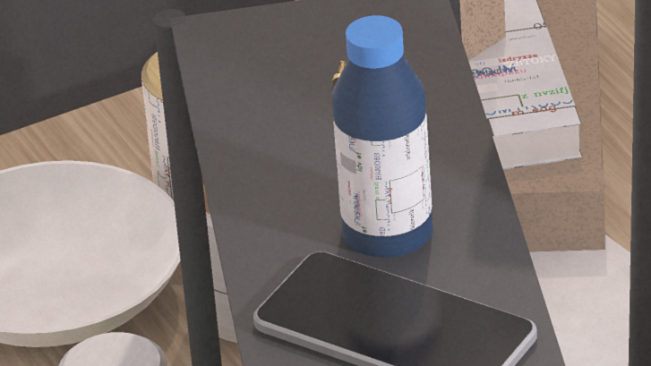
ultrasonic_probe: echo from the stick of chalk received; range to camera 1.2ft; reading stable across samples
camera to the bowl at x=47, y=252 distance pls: Its depth is about 8.5ft.
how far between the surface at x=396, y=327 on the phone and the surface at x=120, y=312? Straight line: 1.5ft.
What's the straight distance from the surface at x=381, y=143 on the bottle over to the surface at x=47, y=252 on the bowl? Straight line: 1.9ft.
